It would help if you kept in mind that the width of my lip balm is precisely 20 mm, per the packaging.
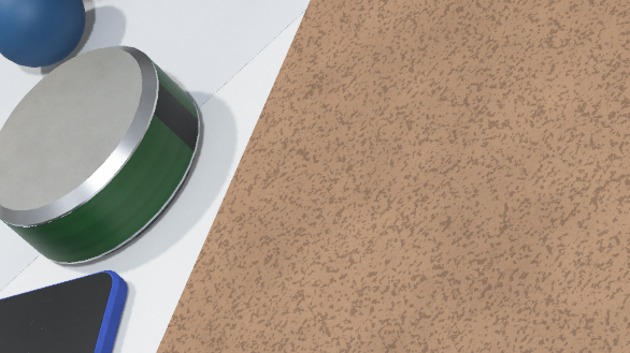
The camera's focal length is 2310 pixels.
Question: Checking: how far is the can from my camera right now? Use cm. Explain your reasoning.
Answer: Real size ≈ 8.3 cm
Edges: (18, 233), (168, 77)
Apparent size = √((168 − 18)² + (233 − 77)²) = 216 px
Distance from the camera = focal length × real size ÷ apparent size = 2310 × 8.3 ÷ 216 = 88.8 cm
